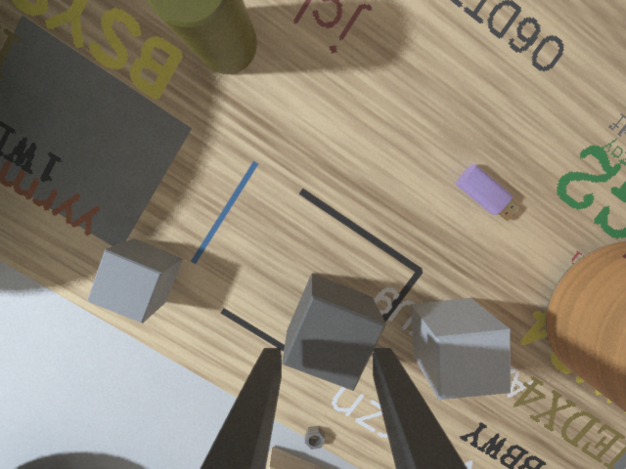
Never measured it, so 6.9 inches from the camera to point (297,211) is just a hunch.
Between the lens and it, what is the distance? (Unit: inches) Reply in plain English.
Approximately 6.4 inches.
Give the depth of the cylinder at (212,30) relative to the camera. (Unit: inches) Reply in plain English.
Maybe 4.2 inches.
